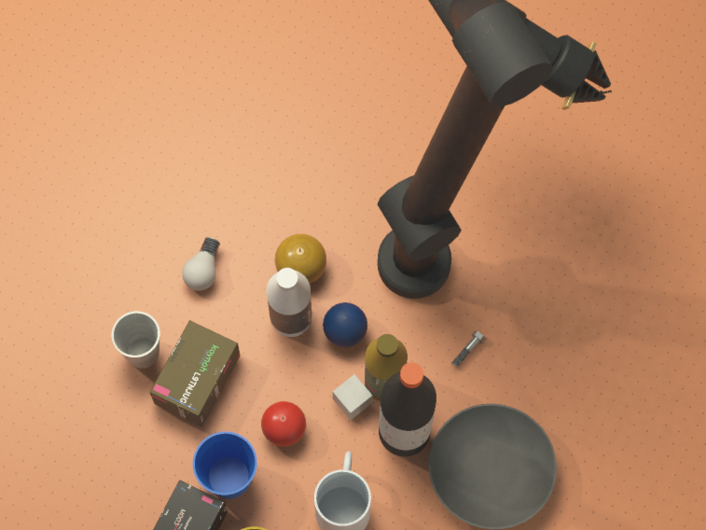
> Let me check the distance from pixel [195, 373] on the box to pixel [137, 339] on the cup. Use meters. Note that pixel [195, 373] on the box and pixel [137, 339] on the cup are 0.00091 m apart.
That 0.00091 m doesn't fit this picture. I'd estimate 0.13 m.
